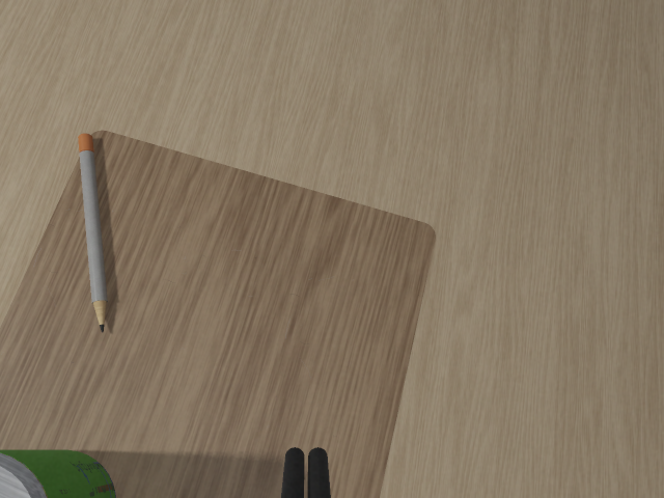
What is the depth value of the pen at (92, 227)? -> 39 cm
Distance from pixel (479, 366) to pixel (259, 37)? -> 30 cm
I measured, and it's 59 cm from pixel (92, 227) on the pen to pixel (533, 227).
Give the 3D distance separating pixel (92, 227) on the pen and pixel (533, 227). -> 59 cm
